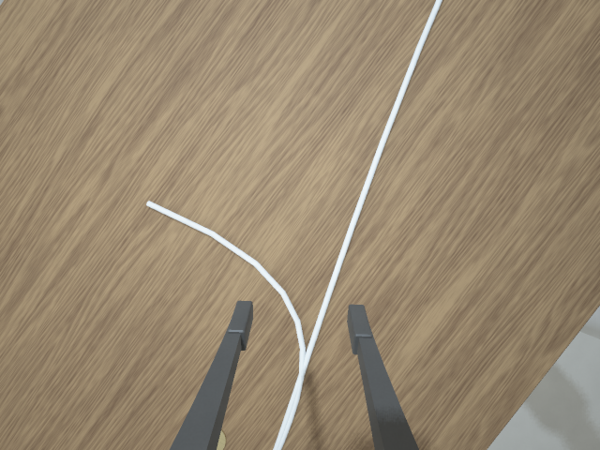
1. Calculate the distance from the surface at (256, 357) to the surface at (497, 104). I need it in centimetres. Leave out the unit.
30.4
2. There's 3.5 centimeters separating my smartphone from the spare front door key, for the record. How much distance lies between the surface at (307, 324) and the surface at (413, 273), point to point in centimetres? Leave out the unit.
10.3
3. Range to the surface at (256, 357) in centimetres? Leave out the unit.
28.7
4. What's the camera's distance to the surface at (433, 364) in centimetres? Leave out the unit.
27.6
